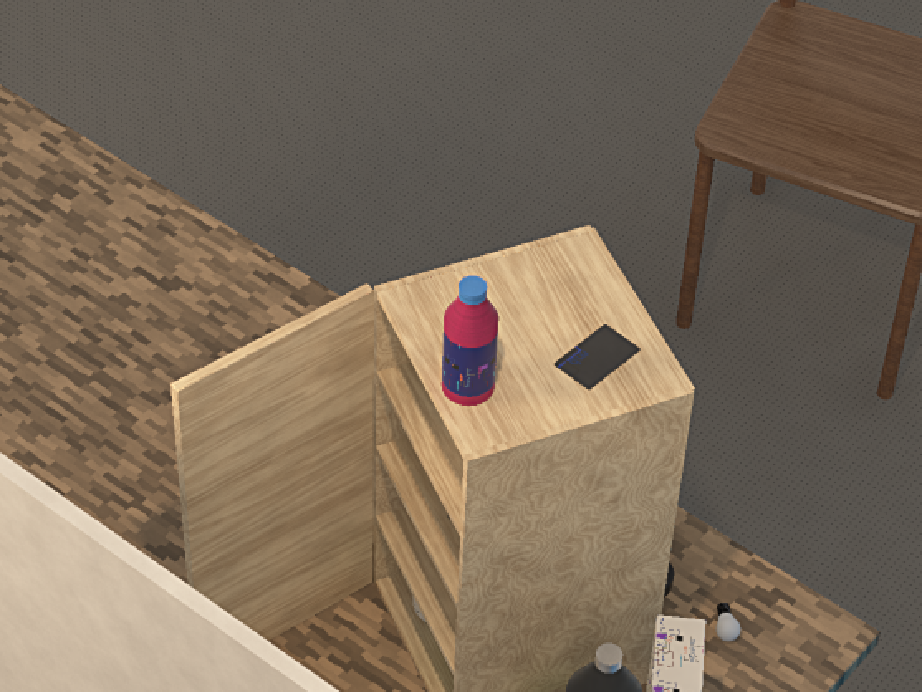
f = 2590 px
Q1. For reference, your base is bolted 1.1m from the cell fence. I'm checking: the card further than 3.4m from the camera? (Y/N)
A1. N

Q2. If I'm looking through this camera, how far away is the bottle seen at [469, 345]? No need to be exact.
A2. 2.7m.

